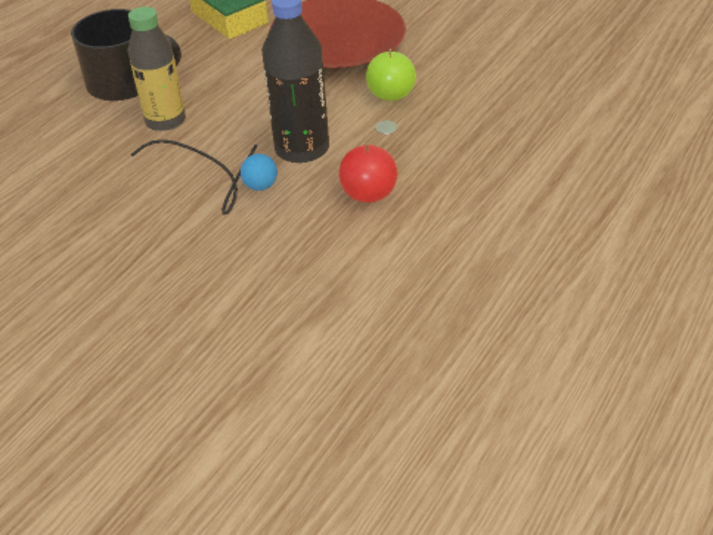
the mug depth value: 1133 millimeters
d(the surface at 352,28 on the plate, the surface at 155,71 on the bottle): 308 millimeters
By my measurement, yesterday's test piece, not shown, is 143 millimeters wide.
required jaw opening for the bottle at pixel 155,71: 47 millimeters
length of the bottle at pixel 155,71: 147 millimeters
